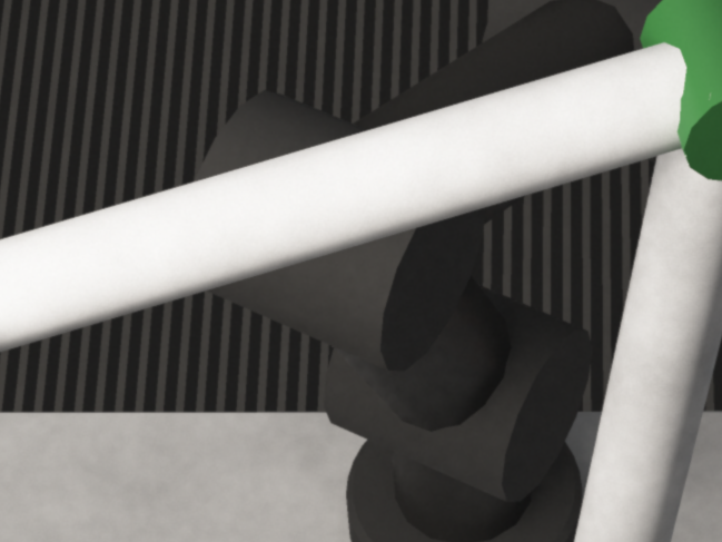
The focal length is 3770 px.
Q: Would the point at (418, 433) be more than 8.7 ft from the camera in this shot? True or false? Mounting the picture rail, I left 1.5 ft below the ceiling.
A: False
